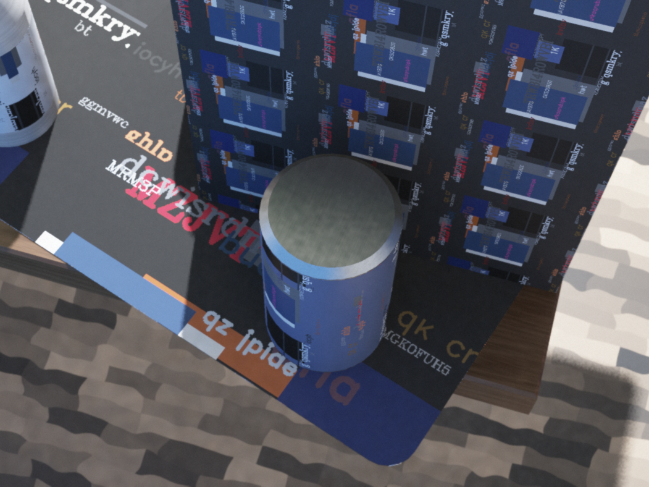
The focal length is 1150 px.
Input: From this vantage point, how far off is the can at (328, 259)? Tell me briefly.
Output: It's roughly 511 mm from the lens.
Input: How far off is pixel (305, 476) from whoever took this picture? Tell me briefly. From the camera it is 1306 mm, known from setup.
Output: I'll go with the given 1306 mm.
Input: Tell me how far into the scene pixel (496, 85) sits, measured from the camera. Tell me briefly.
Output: The camera is 494 mm from pixel (496, 85).
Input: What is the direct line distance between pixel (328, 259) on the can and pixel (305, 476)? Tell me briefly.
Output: Straight line: 836 mm.
